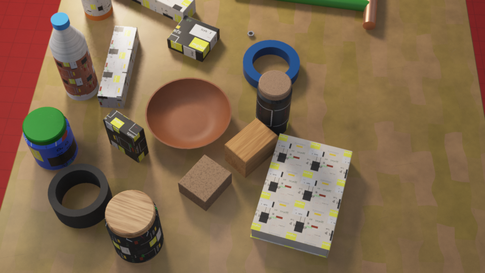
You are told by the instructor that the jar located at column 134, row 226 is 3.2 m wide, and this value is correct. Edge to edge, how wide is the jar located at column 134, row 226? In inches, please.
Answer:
3.2 m can't be right. It looks like about 3.2 inches.
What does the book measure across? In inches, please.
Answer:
5.3 inches
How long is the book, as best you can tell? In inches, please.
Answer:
7.9 inches
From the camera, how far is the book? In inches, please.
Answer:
44 inches
